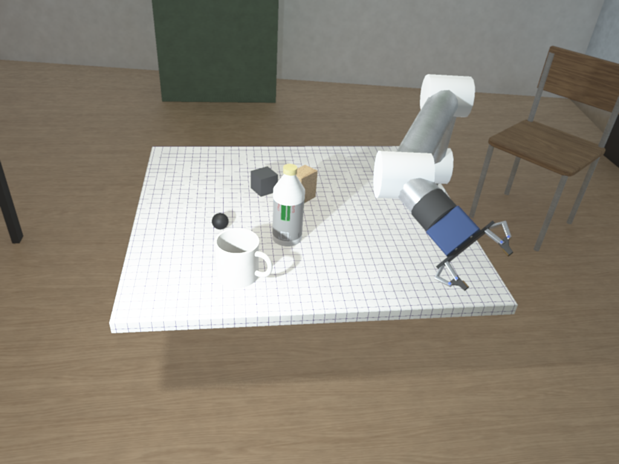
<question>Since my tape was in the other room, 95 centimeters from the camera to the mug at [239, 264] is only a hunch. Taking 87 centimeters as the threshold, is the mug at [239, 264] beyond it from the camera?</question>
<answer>yes</answer>
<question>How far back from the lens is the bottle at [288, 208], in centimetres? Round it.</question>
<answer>116</answer>
